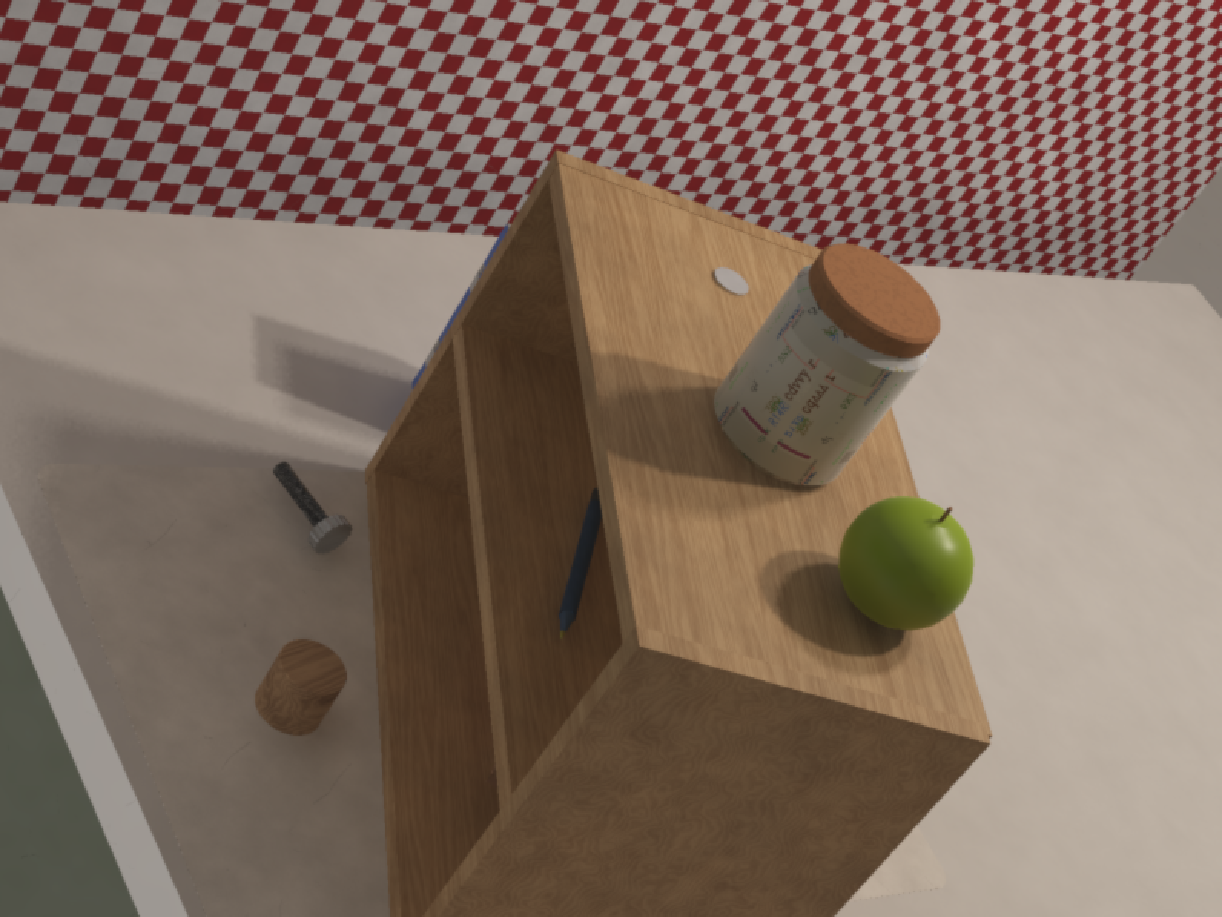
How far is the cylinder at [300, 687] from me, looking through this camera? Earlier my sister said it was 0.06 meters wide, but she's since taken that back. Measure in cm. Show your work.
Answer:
Physical span ≈ 4.2 cm
Edges: (271, 668), (330, 706)
Span in pixels = √((330 - 271)² + (706 - 668)²) = 70 px
Focal length ≈ 2280 px
Depth = focal length × physical span / span in pixels = 2280 × 4.2 / 70 = 136.8 cm
